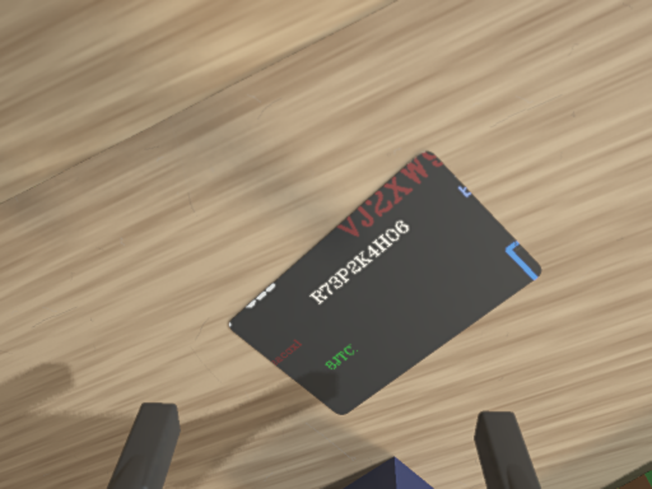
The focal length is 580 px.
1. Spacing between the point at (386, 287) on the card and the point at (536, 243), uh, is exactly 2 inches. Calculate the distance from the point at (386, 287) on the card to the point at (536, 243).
2 inches
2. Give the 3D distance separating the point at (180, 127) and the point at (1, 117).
roughly 2 inches
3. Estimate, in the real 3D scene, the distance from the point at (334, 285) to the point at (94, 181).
roughly 3 inches
